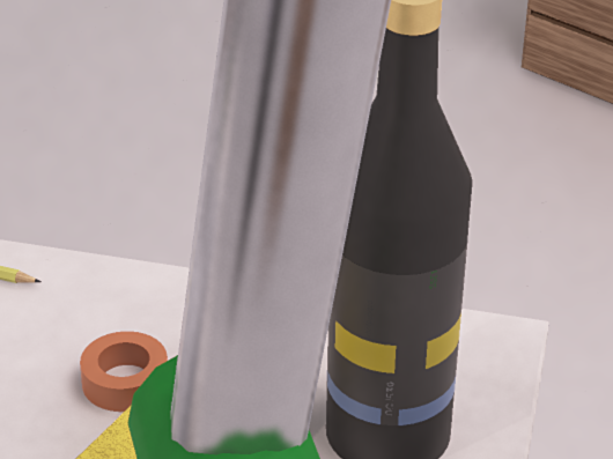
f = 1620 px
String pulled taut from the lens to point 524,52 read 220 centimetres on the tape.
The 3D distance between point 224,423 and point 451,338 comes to 21.9 centimetres.
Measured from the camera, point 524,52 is 220 centimetres away.
